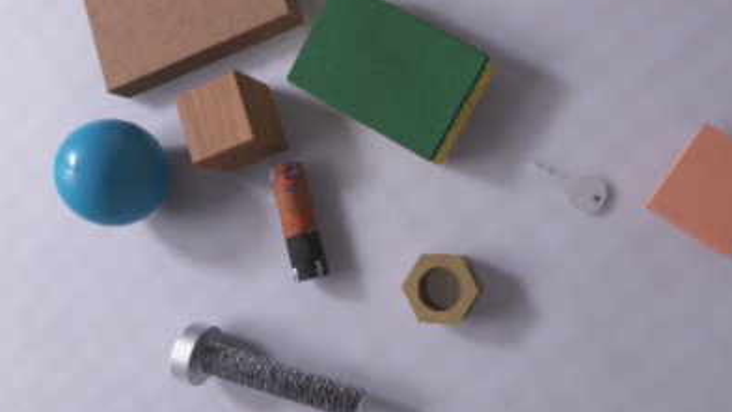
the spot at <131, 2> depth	0.447 meters
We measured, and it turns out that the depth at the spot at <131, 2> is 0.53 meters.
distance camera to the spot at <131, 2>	0.53 meters
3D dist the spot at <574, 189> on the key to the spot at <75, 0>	0.432 meters
